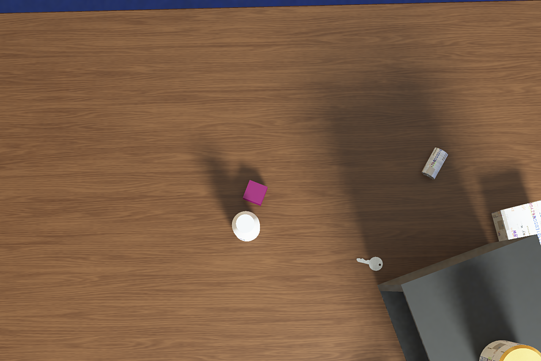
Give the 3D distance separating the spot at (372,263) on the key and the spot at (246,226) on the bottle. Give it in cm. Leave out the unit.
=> 26
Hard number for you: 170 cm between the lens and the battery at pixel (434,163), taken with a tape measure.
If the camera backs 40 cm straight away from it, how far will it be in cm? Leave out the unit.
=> 210
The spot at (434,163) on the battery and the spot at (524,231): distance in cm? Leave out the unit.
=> 19
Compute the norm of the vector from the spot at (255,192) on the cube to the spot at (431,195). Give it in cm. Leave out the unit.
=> 31
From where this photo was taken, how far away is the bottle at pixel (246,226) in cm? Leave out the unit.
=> 159
